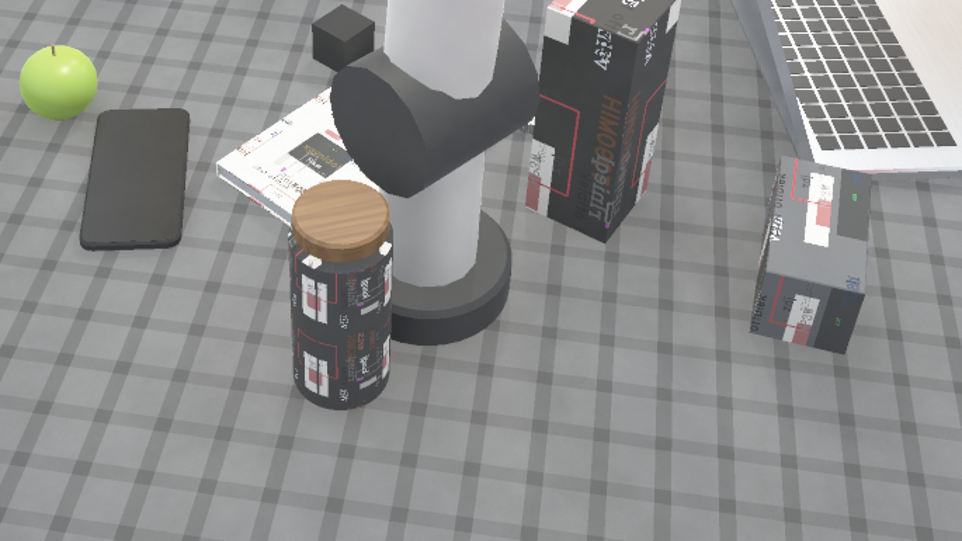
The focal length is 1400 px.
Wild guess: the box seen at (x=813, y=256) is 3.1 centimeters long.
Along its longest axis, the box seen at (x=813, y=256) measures 13.1 centimeters.
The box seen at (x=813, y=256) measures 6.9 centimeters across.
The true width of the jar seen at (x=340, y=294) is 6 centimeters.
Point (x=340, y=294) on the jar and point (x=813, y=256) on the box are 33.1 centimeters apart.
